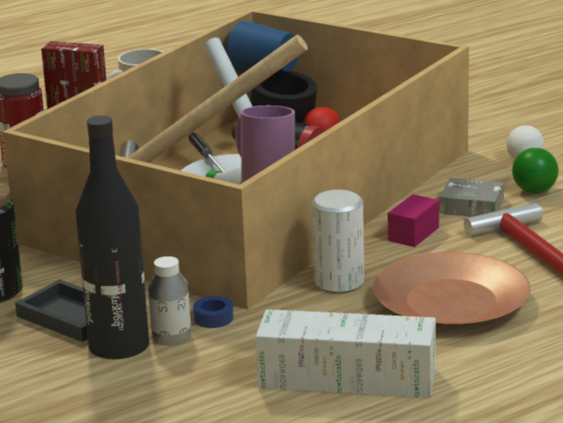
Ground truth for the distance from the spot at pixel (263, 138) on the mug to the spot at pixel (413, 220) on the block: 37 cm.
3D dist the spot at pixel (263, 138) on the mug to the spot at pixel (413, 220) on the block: 37 cm
